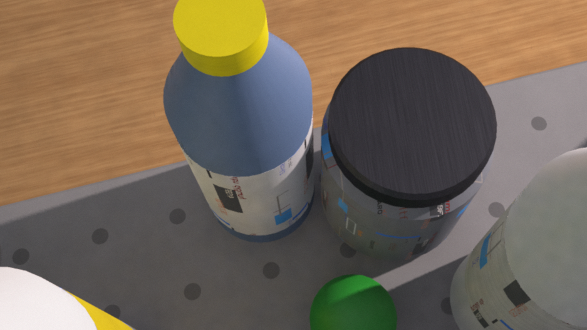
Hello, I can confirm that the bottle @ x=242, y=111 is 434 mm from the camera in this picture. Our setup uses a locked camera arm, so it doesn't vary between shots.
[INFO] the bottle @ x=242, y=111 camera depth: 434 mm
